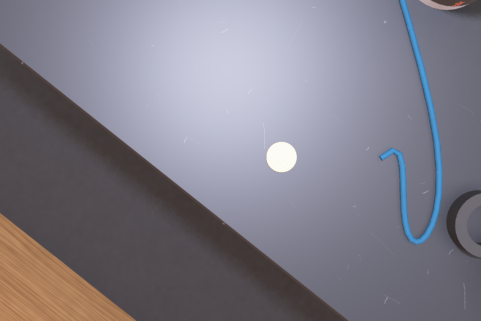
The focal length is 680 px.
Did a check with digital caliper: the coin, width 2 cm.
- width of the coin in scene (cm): 2
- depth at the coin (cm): 45
